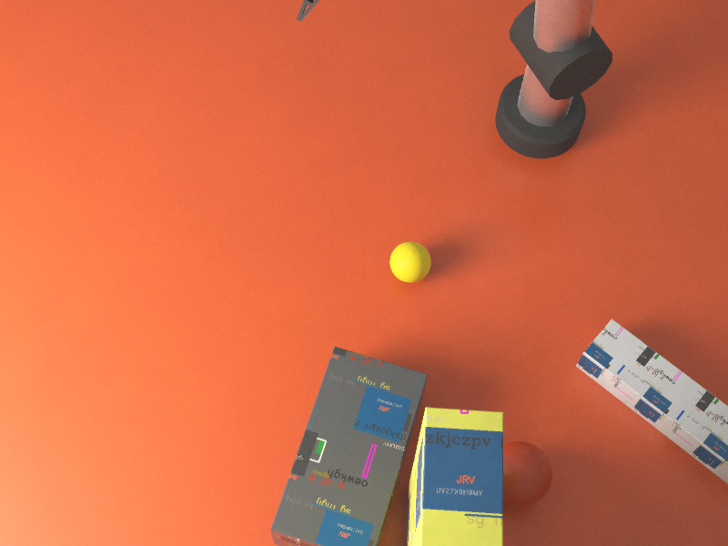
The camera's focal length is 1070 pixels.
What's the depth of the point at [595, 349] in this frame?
approximately 984mm
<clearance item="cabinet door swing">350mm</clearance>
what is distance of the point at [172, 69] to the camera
approximately 1156mm
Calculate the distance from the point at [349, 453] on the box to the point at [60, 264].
approximately 358mm
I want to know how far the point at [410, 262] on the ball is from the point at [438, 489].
approximately 317mm
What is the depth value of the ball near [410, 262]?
approximately 1018mm
